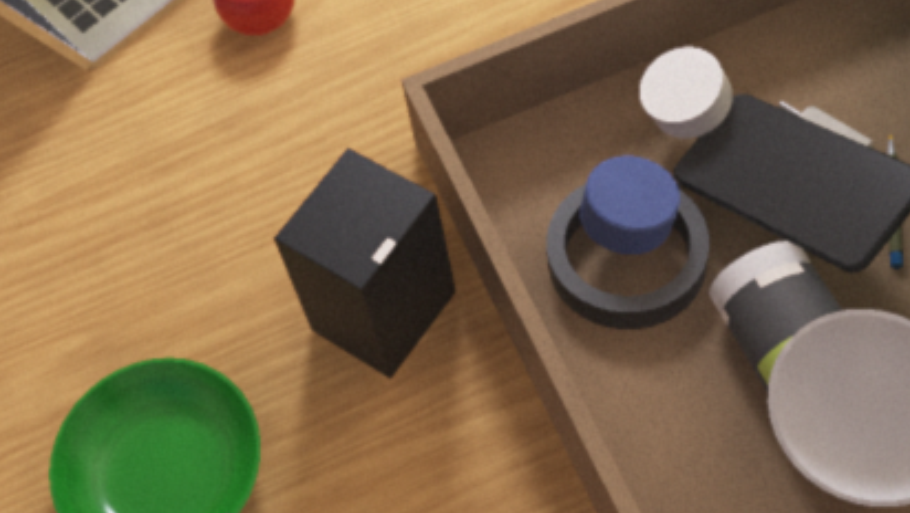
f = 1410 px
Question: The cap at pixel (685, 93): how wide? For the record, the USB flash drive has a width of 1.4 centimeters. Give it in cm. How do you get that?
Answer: Depth ≈ 87.3 cm
Edge pixels: (651, 114), (721, 72)
Apparent size = √((721 - 651)² + (114 - 72)²) = 82 px
Physical size = depth · apparent size / focal length = 87.3 · 82 / 1410 = 5.1 cm
